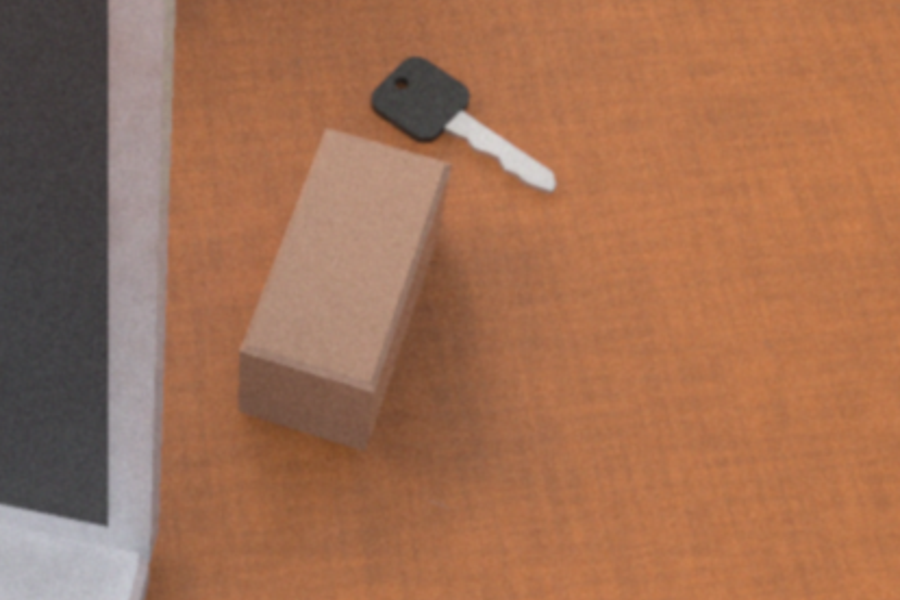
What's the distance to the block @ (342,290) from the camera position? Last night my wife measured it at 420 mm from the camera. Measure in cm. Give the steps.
Depth ≈ 42.0 cm, as given
So the depth is 42.0 cm.
